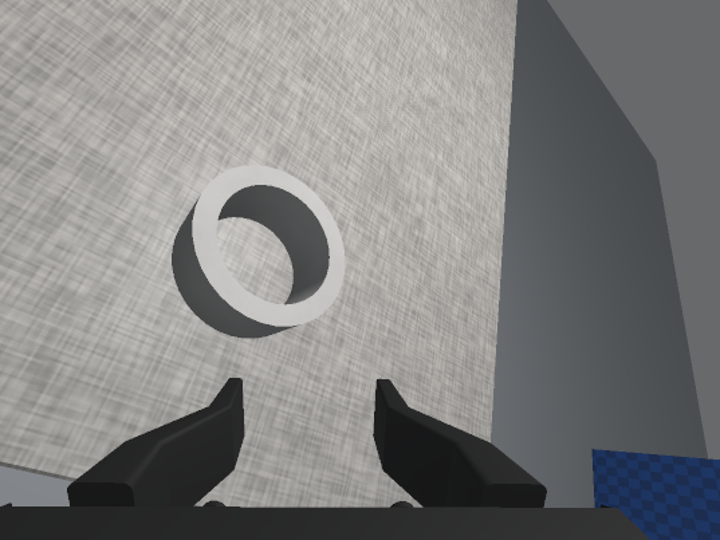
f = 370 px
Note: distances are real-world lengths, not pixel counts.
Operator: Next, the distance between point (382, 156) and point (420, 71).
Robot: 168 mm
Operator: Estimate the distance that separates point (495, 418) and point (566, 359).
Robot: 839 mm
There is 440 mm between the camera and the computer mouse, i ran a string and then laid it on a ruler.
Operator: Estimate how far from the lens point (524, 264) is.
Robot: 2249 mm
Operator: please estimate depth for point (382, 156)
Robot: 392 mm
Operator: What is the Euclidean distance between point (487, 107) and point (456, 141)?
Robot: 129 mm
